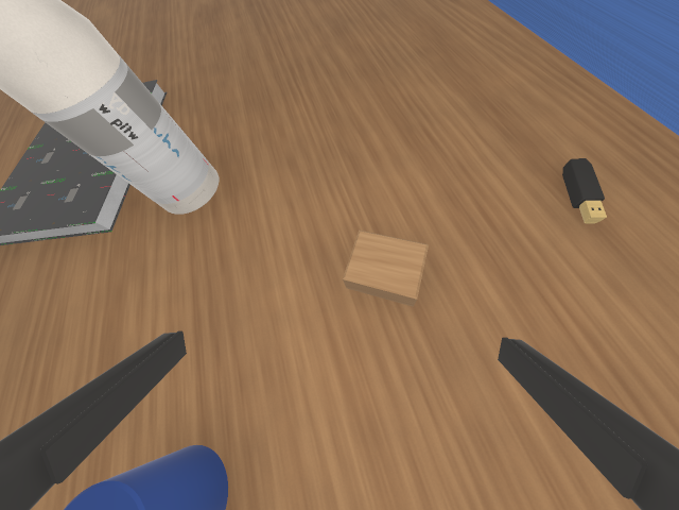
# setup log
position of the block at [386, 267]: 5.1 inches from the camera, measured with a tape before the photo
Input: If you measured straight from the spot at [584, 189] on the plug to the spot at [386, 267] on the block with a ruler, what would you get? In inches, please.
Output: 4.8
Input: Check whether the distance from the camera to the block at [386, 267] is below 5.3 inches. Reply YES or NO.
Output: YES
